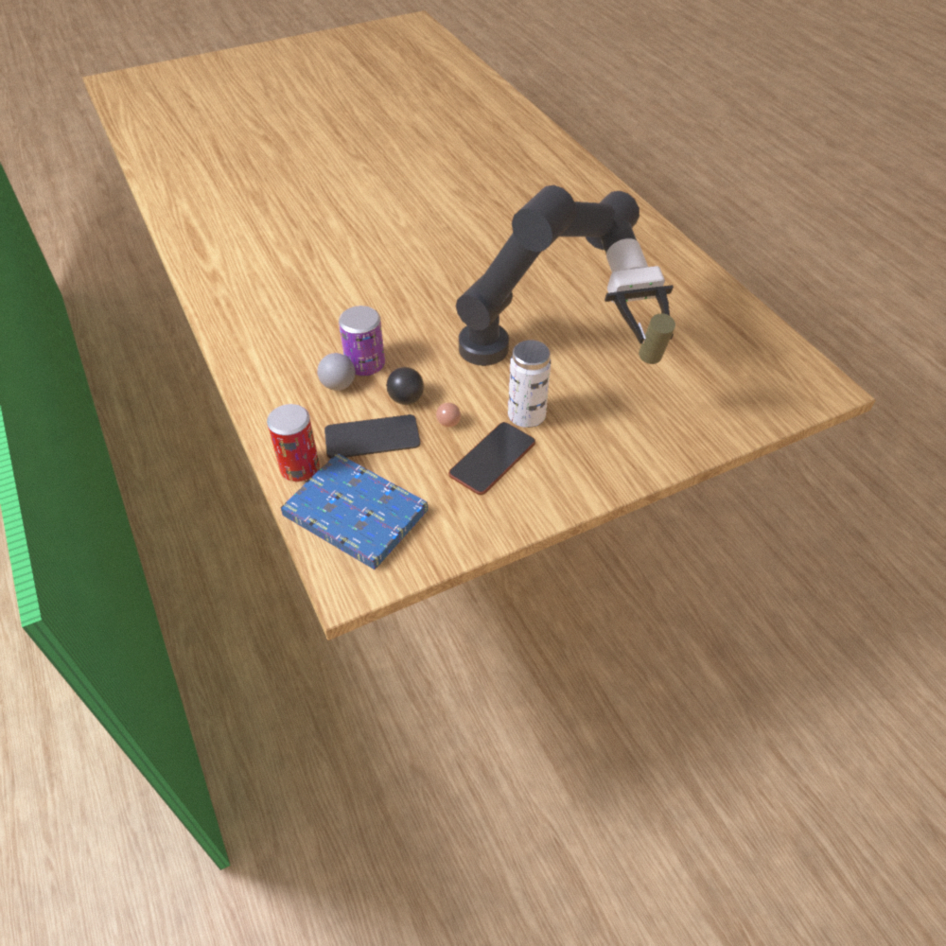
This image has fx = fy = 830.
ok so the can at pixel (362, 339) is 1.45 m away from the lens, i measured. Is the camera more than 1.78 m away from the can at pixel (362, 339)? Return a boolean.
false
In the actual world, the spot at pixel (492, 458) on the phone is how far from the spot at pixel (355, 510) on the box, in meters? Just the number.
0.25
